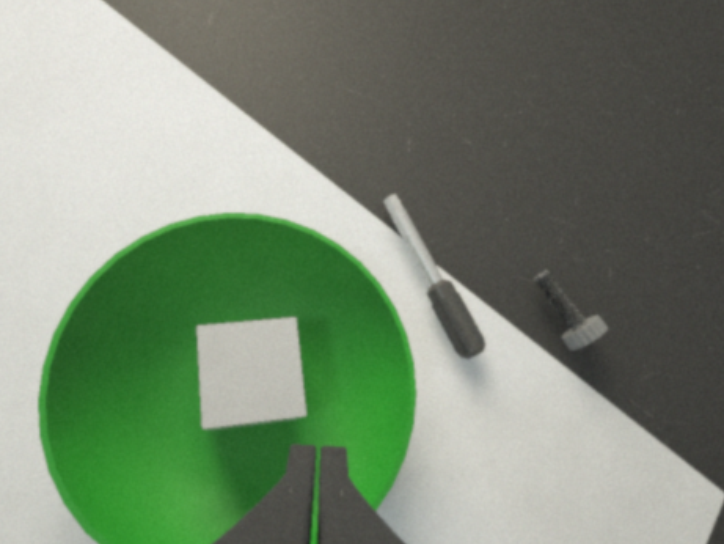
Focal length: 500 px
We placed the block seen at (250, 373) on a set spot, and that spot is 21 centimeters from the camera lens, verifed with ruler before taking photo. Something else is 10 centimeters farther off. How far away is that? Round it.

31 centimeters

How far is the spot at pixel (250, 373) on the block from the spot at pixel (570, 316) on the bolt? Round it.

19 centimeters

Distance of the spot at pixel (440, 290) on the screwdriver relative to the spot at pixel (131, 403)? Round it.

17 centimeters

